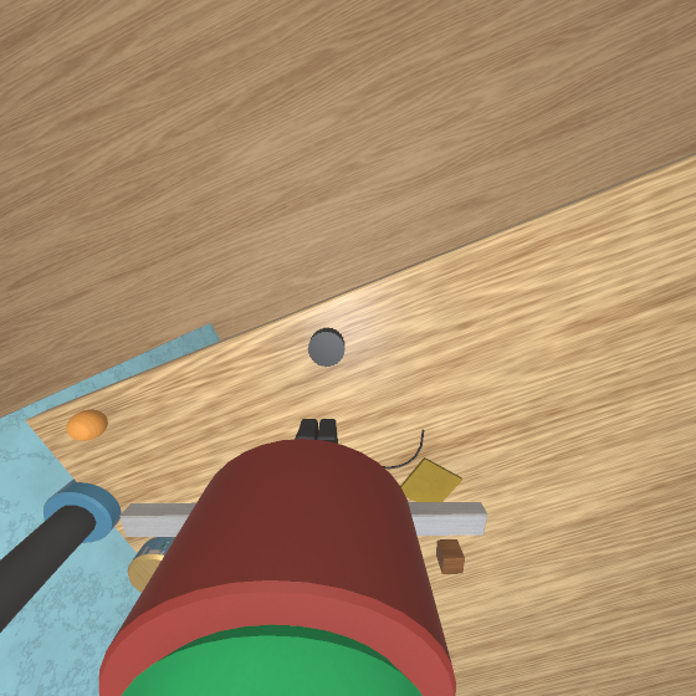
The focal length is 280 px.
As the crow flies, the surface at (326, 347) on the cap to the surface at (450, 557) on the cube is 0.36 m.
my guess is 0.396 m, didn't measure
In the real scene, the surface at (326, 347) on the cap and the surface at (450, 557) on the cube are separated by 0.36 m, point to point.
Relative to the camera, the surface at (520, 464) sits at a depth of 0.388 m.
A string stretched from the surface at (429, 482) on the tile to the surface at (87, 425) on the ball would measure 0.436 m.
